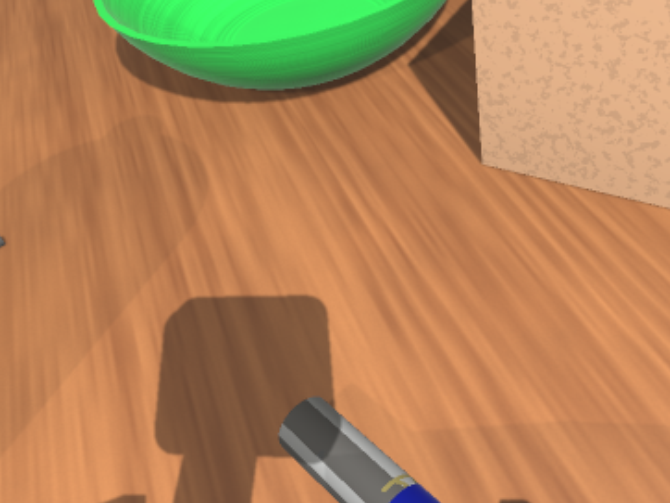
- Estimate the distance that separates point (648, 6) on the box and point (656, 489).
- around 4.3 inches
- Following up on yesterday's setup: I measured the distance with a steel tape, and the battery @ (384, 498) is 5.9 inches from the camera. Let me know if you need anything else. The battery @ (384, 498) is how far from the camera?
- 5.9 inches
